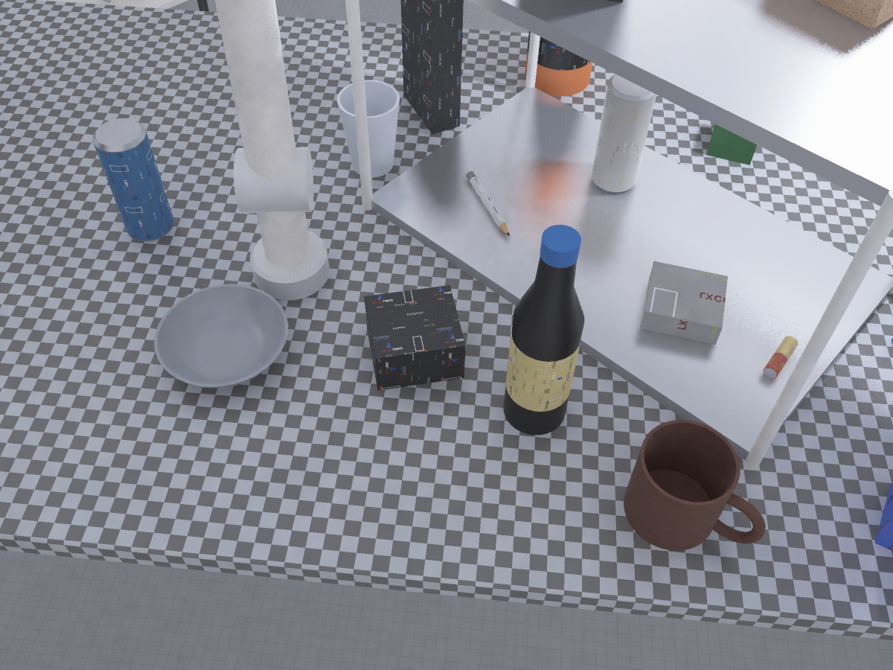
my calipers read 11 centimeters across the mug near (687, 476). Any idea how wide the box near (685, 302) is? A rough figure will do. roughly 9 centimeters
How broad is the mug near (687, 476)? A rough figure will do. 11 centimeters
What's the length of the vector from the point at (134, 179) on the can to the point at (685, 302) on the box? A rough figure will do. roughly 68 centimeters
